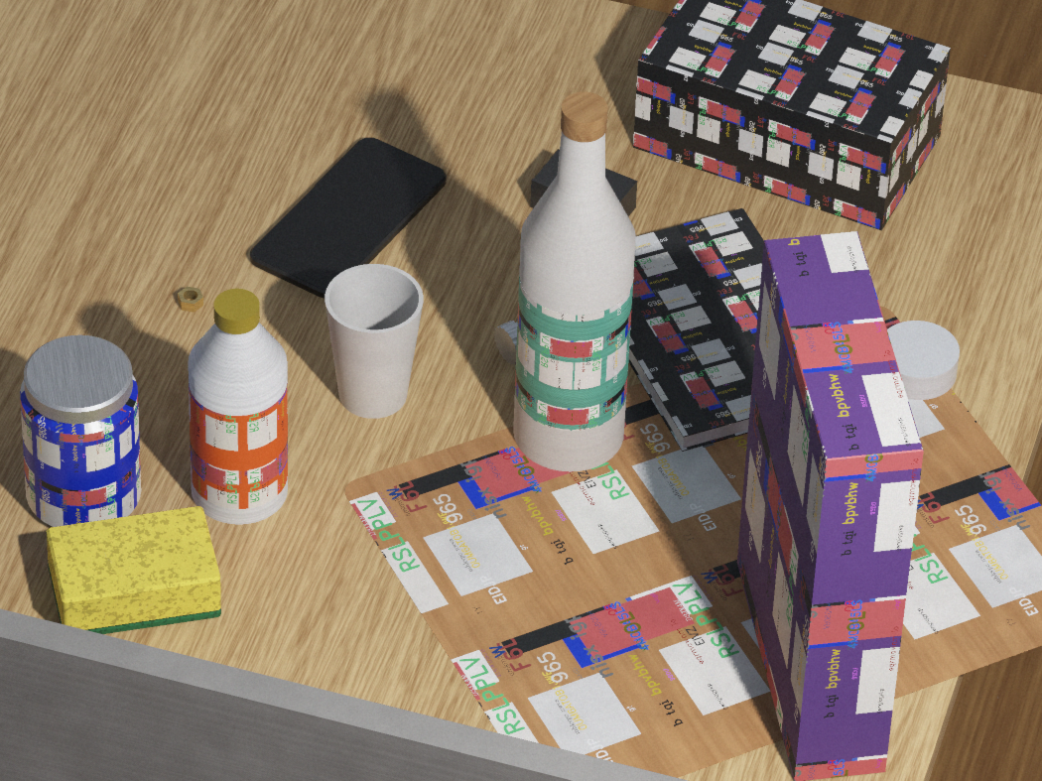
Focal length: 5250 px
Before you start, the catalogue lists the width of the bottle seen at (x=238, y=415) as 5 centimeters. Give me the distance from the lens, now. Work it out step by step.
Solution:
Real span = 5.0 cm (given)
Edges: (189, 406), (287, 406)
Span in pixels = 287 - 189 = 98 px
Distance = focal length * real span / span in pixels = 5250 * 5.0 / 98 = 267.9 cm
